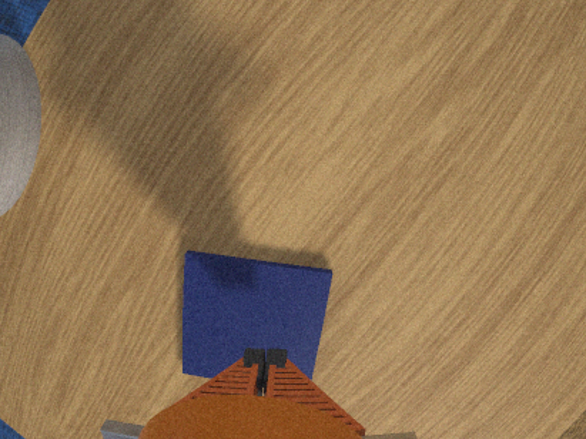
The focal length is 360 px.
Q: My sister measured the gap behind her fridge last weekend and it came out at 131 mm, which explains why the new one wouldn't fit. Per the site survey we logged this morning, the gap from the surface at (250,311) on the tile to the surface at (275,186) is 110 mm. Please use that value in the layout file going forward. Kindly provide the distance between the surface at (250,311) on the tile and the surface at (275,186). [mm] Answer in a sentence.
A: That's given as 110 mm.
